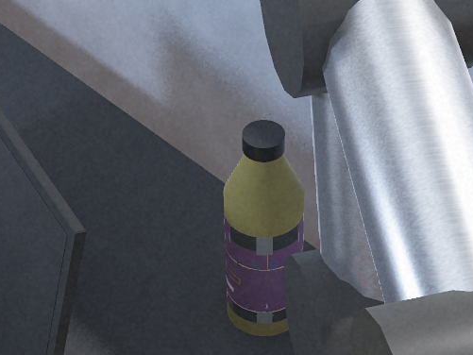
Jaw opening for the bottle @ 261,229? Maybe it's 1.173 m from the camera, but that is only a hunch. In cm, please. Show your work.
Distance from the camera ≈ 103.3 cm
Edge pixels: (225, 228), (303, 228)
Apparent size = 303 - 225 = 78 px
Focal length ≈ 1420 px
True size = distance from the camera * apparent size / focal length = 103.3 * 78 / 1420 = 5.7 cm
